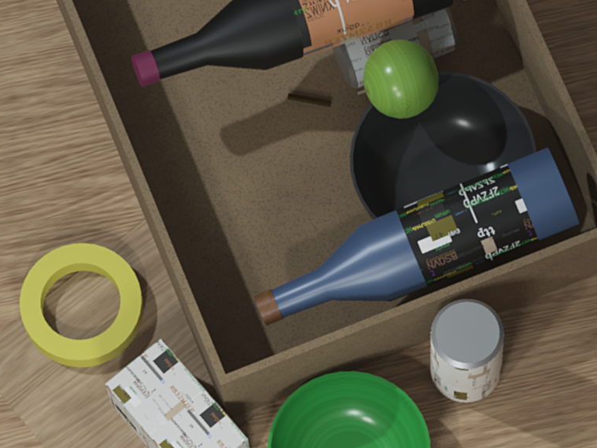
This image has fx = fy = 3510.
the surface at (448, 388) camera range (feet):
10.7
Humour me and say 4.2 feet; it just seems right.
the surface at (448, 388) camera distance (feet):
10.7
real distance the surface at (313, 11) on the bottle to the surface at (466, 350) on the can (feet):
1.1
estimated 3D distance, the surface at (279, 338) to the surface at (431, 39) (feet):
1
